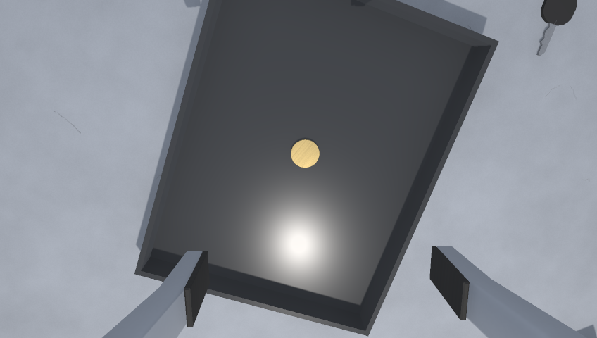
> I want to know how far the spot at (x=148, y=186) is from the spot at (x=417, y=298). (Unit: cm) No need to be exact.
Around 25 centimeters
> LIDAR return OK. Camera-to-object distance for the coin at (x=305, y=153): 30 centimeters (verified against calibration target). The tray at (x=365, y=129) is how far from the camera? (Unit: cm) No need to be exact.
Around 30 centimeters
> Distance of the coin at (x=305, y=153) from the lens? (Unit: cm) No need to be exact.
30 centimeters
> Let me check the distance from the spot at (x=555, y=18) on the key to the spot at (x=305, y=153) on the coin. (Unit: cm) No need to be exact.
Around 21 centimeters
